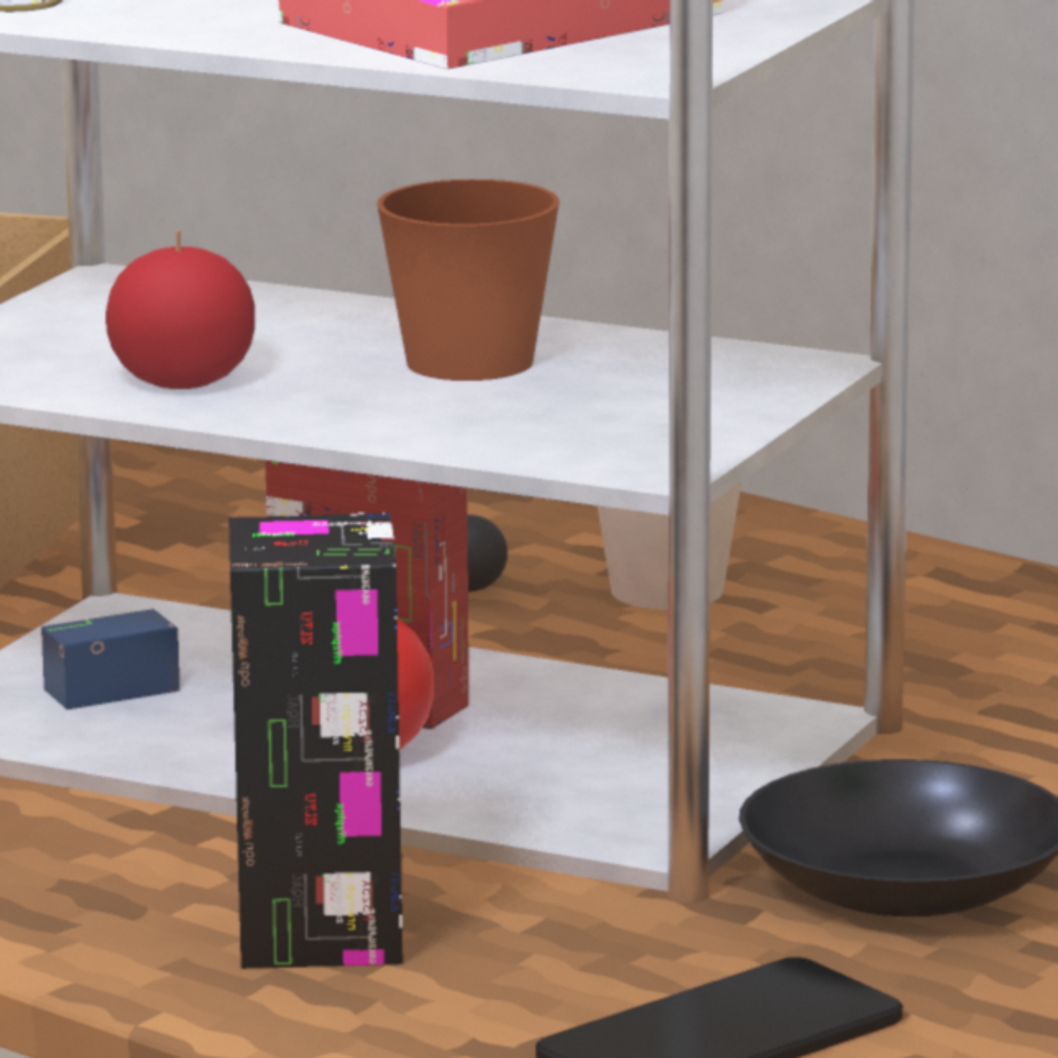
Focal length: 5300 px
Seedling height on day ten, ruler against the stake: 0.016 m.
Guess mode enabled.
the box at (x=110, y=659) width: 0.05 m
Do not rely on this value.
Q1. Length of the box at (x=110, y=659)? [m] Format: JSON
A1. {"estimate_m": 0.07}

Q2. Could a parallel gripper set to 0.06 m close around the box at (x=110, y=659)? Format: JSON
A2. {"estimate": true}

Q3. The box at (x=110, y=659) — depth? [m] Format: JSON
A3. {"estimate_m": 2.74}

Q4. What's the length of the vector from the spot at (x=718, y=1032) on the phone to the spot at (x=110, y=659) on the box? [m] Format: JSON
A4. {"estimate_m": 0.52}

